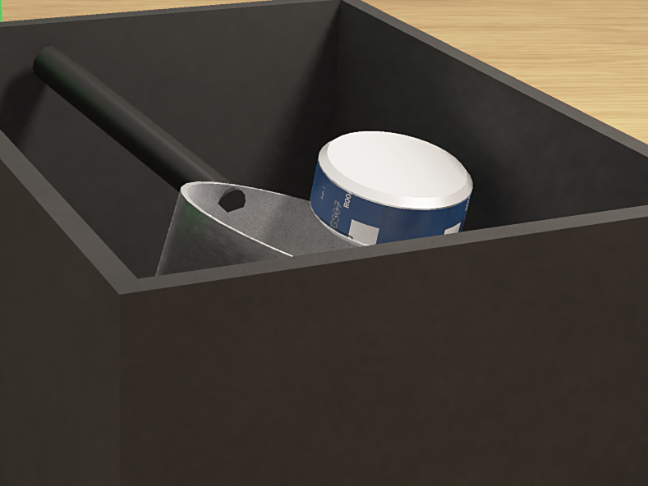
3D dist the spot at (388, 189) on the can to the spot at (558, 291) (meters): 0.175
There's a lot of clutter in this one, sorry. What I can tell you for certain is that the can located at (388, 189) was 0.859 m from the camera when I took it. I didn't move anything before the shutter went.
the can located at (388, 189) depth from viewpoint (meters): 0.859
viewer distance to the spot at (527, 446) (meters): 0.729
